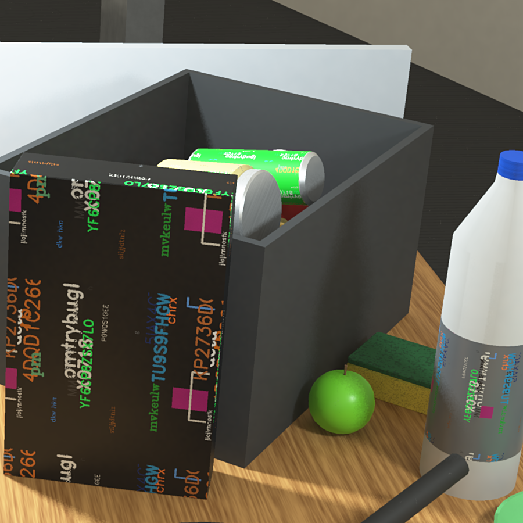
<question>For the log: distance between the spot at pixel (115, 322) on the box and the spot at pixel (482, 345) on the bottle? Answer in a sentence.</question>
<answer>As the crow flies, the spot at pixel (115, 322) on the box to the spot at pixel (482, 345) on the bottle is 1 ft.</answer>
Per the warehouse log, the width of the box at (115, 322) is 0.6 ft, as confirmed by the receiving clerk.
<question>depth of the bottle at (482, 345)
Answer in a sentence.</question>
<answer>Seen from the camera, the bottle at (482, 345) lies at a depth of 4.4 ft.</answer>
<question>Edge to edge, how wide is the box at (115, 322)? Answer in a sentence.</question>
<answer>The width across the box at (115, 322) works out to 0.6 ft.</answer>
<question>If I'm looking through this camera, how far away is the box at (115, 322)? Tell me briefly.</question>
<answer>The depth of the box at (115, 322) is 4.4 ft.</answer>
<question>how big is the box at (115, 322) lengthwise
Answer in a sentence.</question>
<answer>The span of the box at (115, 322) along its longest direction is 0.9 ft.</answer>
